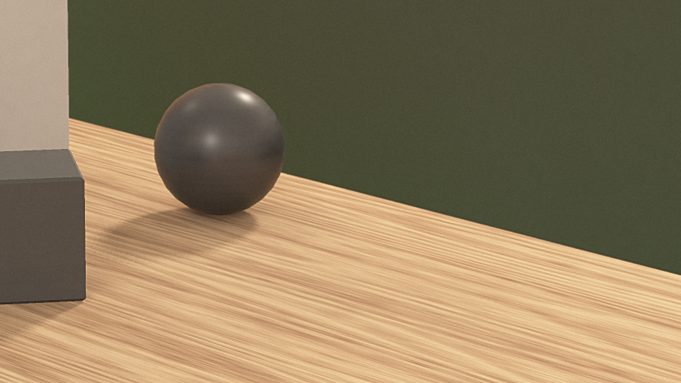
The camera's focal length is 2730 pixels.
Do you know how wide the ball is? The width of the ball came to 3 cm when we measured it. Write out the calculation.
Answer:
Physical size ≈ 3.0 cm (as stated)
There's nothing to calculate: the width is 3.0 cm.
